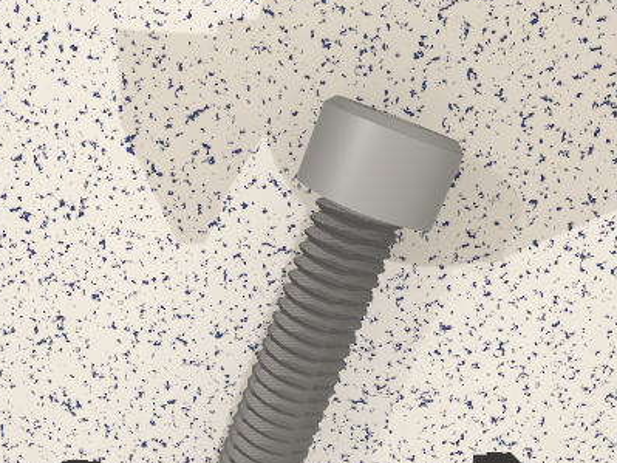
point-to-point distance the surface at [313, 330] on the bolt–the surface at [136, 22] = 81 millimetres
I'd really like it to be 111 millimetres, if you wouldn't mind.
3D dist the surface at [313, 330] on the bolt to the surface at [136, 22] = 81 millimetres
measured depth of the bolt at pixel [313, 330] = 146 millimetres
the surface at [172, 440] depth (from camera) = 179 millimetres
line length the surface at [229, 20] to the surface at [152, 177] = 41 millimetres
